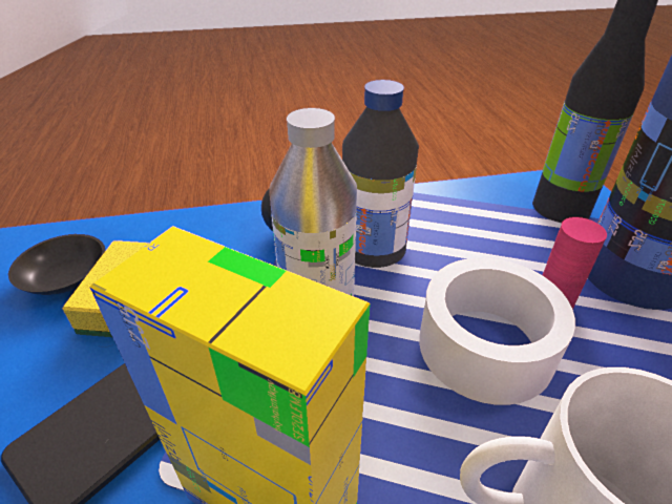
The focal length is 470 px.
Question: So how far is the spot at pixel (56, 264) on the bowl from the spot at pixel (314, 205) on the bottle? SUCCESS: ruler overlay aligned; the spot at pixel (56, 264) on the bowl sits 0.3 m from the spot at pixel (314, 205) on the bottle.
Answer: 0.3 m

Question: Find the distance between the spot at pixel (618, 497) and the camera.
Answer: The depth is 0.289 m.

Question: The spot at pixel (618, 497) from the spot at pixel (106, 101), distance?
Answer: Straight line: 3.491 m.

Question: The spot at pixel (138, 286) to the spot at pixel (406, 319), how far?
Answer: It comes to 0.273 m.

